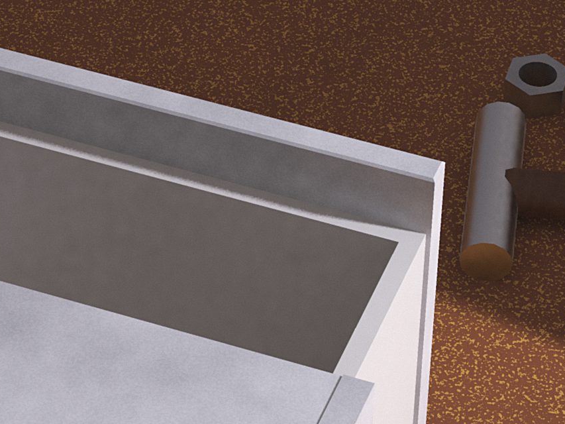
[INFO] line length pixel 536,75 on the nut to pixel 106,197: 513 millimeters
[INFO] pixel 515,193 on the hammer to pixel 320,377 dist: 538 millimeters
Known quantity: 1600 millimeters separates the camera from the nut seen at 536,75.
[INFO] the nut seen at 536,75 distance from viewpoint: 1600 millimeters
